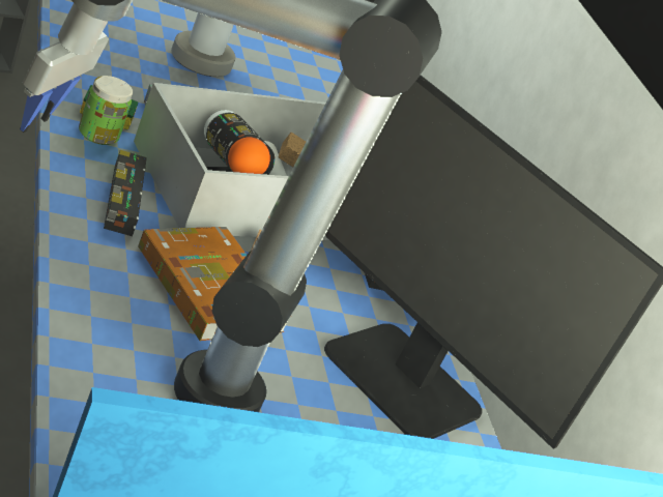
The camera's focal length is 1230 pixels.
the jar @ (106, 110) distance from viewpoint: 2m
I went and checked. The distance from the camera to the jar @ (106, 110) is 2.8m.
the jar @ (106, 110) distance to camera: 2.8m
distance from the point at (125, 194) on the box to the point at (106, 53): 0.7m
